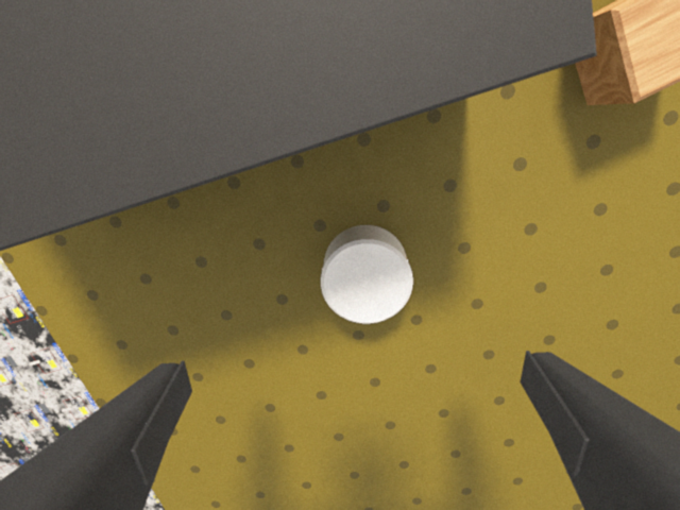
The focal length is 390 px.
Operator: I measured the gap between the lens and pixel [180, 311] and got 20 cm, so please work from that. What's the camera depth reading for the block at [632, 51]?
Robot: 12.6 cm.
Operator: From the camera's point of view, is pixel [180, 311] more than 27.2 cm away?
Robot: Nope.
